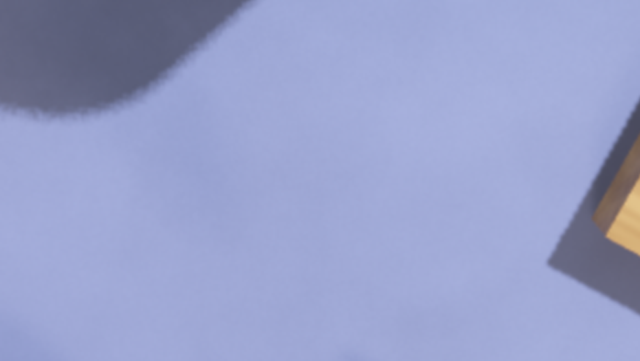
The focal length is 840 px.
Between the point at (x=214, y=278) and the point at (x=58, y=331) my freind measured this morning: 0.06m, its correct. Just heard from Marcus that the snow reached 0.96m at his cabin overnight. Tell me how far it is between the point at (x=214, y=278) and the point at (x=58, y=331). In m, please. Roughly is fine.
0.06m
